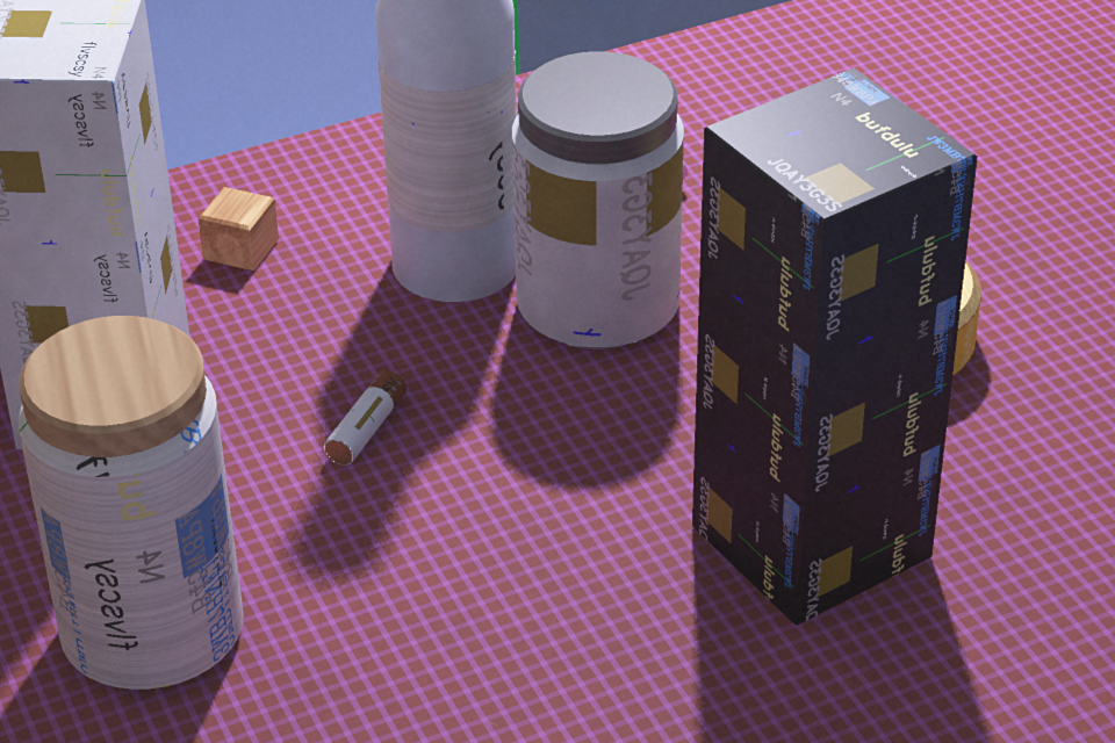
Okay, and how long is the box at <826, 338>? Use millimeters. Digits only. 215
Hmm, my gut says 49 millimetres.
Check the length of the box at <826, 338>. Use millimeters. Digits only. 215
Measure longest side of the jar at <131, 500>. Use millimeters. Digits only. 145
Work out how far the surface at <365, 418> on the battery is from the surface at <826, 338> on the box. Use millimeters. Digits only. 249
